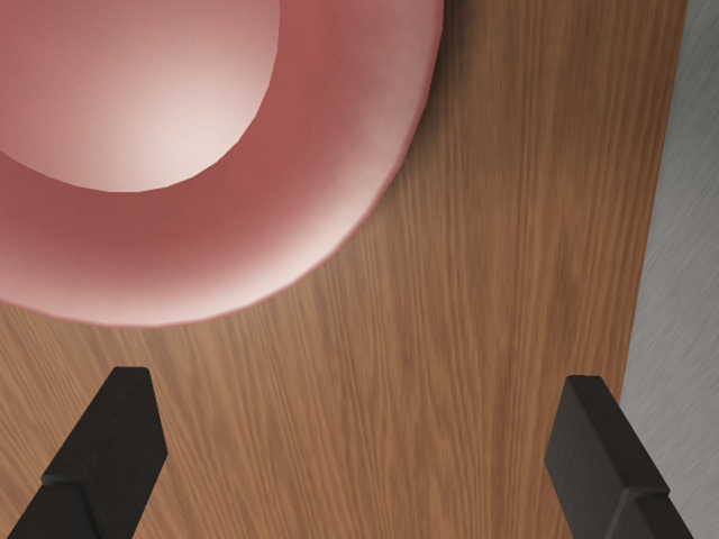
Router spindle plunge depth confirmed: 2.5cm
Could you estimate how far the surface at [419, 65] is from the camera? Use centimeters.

Around 13.7 centimeters.

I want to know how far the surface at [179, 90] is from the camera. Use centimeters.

Around 16.1 centimeters.

